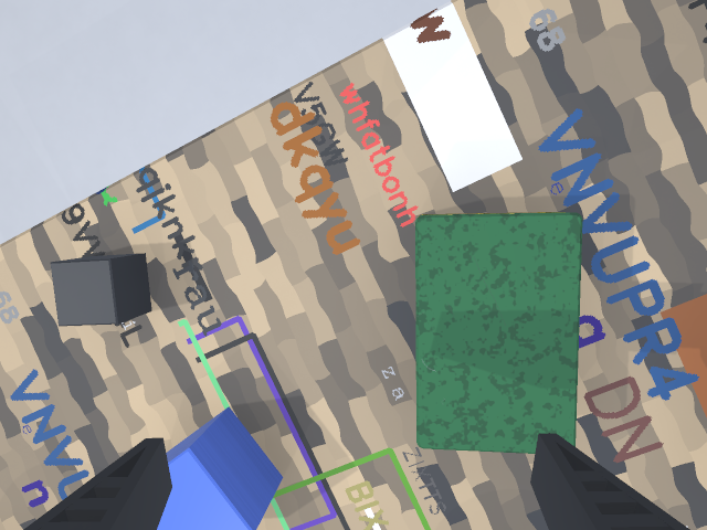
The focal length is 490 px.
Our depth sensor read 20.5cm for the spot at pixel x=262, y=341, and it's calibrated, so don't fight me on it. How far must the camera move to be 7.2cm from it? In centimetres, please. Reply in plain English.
That comes to 13.3cm.
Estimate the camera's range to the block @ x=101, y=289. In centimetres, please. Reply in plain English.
The depth is 18.5cm.
